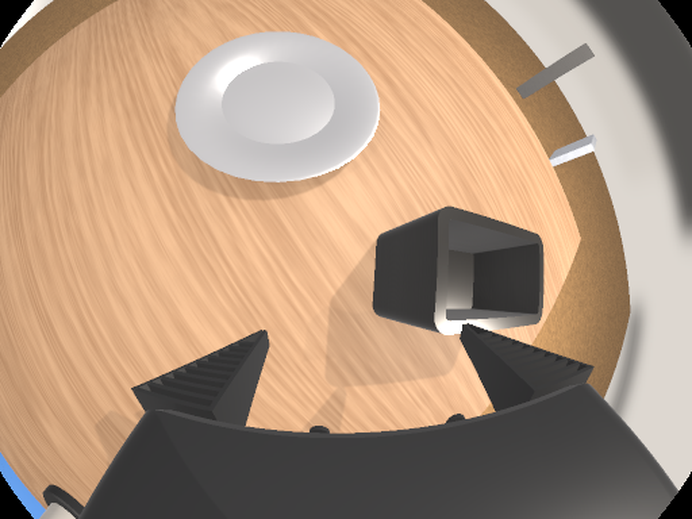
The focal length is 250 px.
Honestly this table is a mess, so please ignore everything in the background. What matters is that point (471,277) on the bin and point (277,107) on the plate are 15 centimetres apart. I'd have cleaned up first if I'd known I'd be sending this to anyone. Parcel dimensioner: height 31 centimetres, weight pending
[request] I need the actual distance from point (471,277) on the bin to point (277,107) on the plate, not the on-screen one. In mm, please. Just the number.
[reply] 150
